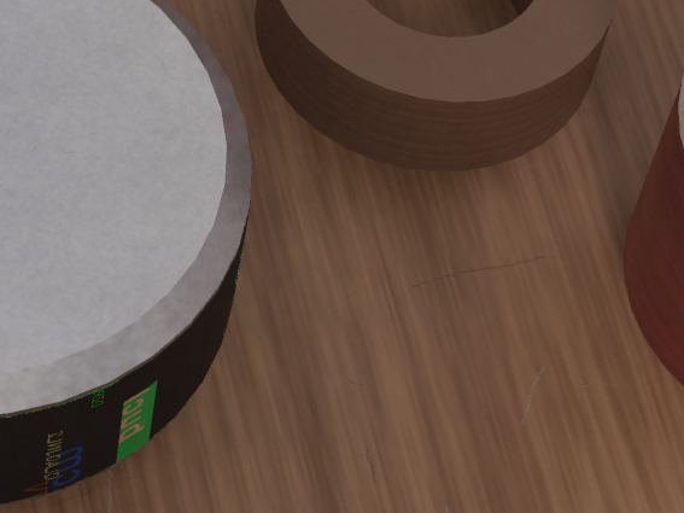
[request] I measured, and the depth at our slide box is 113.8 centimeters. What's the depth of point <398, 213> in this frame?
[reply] 45.5 centimeters
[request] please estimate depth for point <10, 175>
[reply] 40.8 centimeters
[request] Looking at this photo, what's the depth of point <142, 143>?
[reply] 41.4 centimeters
